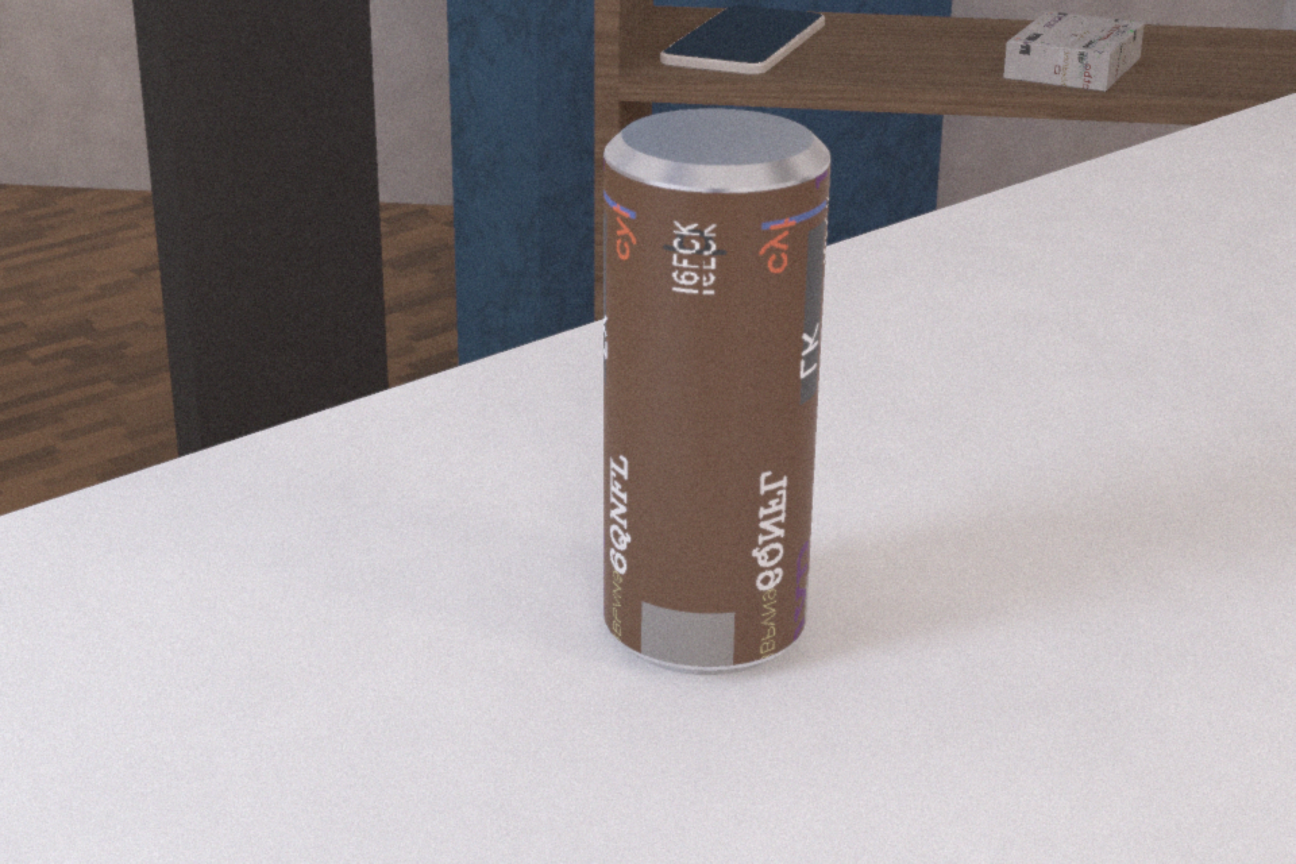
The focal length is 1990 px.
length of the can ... 0.139 m
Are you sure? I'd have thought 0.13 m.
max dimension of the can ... 0.139 m
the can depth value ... 0.464 m
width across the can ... 0.051 m
